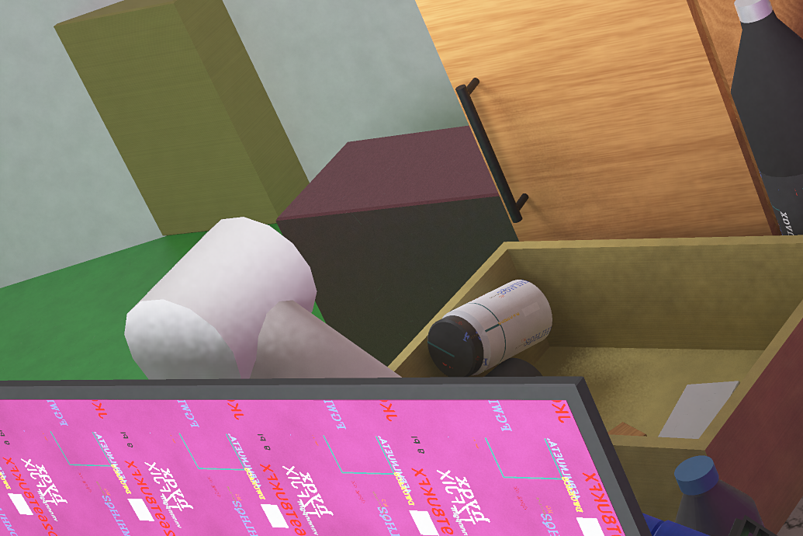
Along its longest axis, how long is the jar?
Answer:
0.12 m
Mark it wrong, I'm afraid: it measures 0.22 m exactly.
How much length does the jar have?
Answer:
0.22 m
